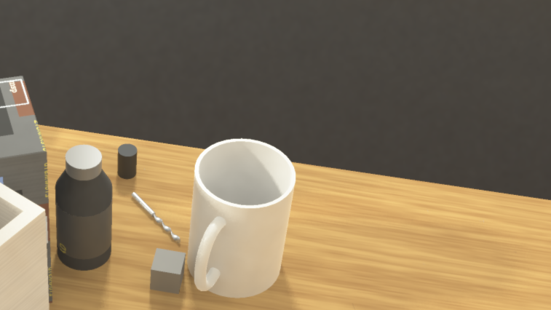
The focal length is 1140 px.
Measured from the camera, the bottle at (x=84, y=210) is 946 millimeters away.
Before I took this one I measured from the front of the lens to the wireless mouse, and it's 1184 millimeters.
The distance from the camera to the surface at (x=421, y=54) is 1334 millimeters.
